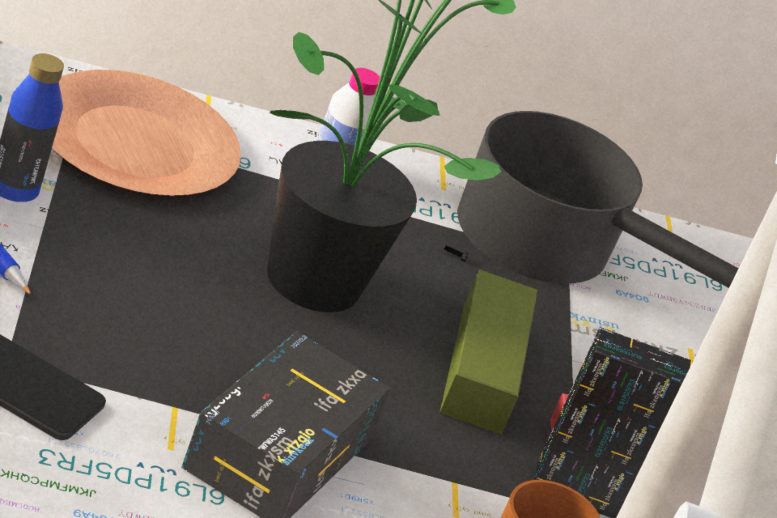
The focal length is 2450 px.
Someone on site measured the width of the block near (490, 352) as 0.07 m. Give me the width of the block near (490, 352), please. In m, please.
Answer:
0.07 m
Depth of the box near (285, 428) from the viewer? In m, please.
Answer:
2.15 m
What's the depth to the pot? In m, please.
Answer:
2.71 m
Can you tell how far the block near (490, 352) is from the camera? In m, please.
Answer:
2.37 m
